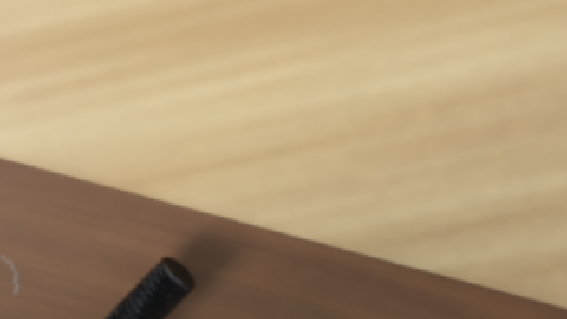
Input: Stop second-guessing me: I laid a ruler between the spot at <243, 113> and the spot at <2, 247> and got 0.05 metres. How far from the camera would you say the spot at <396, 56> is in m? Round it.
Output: approximately 0.12 metres
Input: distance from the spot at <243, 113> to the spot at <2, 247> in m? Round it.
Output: 0.05 metres
